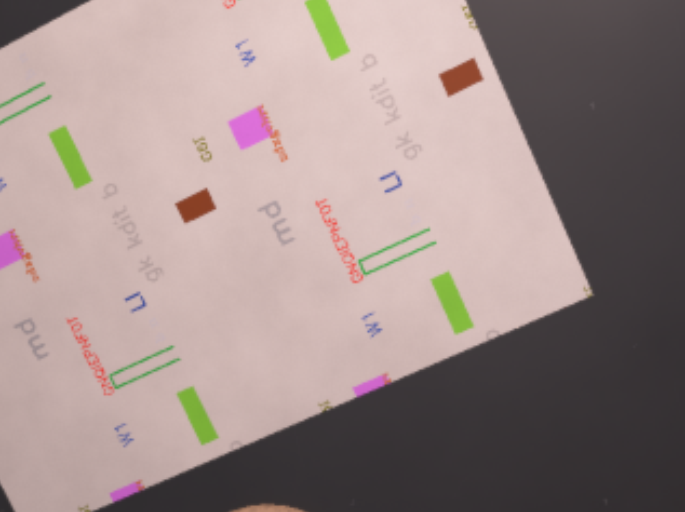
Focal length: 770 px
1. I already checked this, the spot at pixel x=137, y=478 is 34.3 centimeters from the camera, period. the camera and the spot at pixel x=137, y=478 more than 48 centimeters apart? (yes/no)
no
